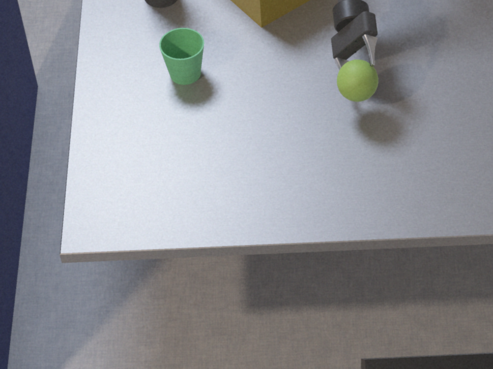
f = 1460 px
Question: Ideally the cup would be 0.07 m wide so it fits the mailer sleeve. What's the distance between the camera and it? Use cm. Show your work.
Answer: True span ~ 8.0 cm
Edge pixels: (162, 56), (202, 56)
Span in the image = 202 - 162 = 40 px
Depth = focal length * true span / span in the image = 1460 * 8.0 / 40 = 292.0 cm
